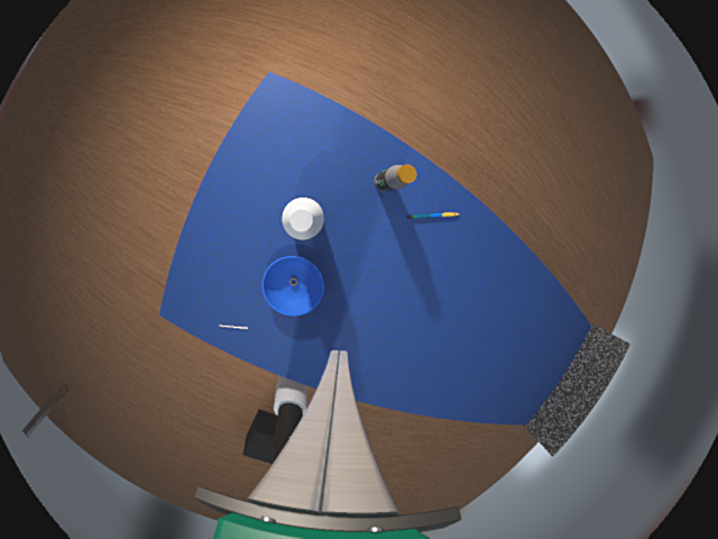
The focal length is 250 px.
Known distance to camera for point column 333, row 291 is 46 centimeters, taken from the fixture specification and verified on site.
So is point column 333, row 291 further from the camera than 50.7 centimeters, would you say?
no
